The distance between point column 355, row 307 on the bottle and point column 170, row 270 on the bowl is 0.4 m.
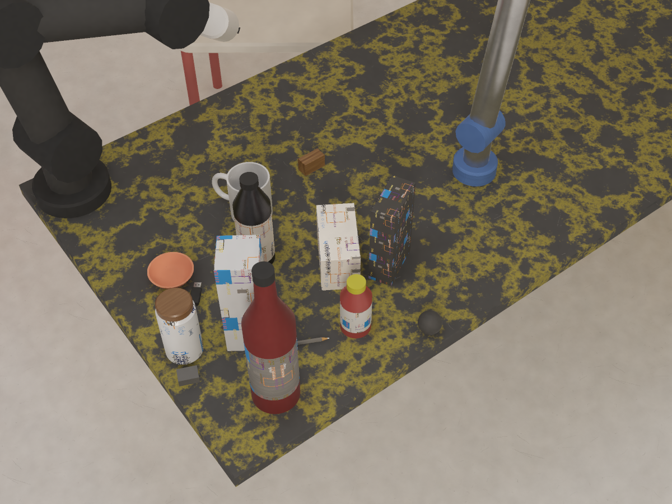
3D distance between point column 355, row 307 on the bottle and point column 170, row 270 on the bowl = 0.4 m
